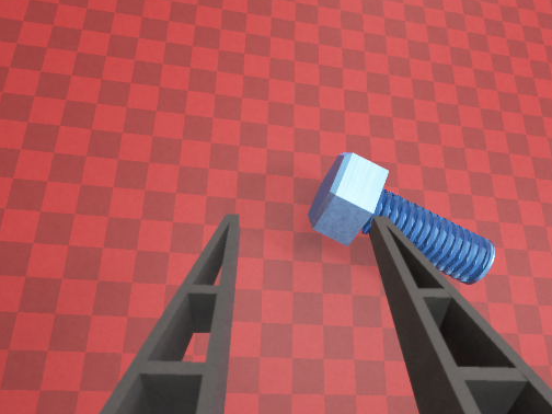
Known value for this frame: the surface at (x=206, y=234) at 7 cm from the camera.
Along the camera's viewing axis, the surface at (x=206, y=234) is 7 cm out.
